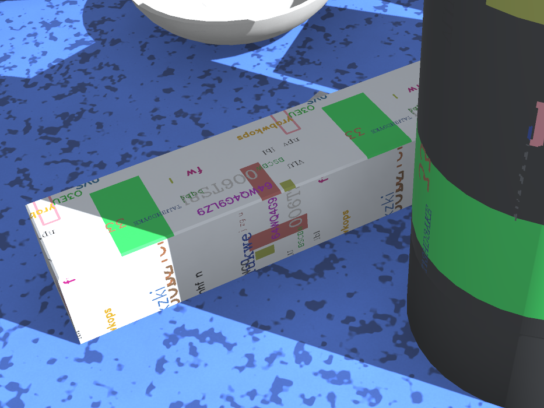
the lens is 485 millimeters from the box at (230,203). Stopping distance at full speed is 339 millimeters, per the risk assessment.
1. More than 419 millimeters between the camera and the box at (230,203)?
Yep.
